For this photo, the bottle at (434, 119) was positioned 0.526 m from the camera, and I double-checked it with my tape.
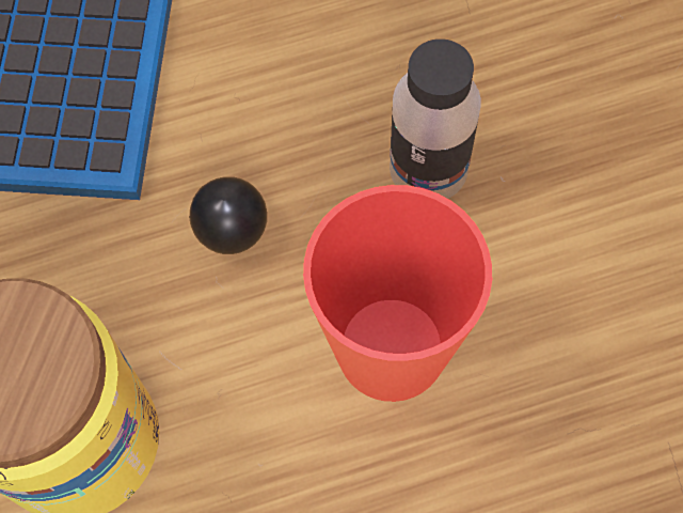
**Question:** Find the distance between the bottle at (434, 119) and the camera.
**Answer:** The range from the camera to the bottle at (434, 119) is 0.526 m.

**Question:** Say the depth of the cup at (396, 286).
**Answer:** The depth of the cup at (396, 286) is 0.562 m.

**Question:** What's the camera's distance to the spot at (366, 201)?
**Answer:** The distance between the lens and the spot at (366, 201) is 0.486 m.

